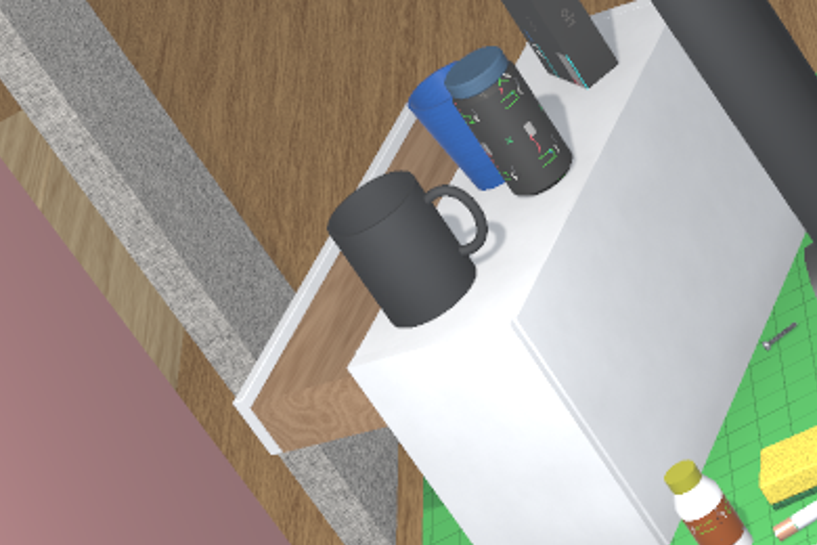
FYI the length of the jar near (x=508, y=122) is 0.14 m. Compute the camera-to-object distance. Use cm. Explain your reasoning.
Real span ≈ 14.0 cm, as given
Edge pixels: (465, 56), (551, 185)
Apparent span = sqrt((551 - 465)^2 + (185 - 56)^2) = 155 px
Focal length ≈ 3570 px
Distance = focal length * real span / apparent span = 3570 * 14.0 / 155 = 322.5 cm
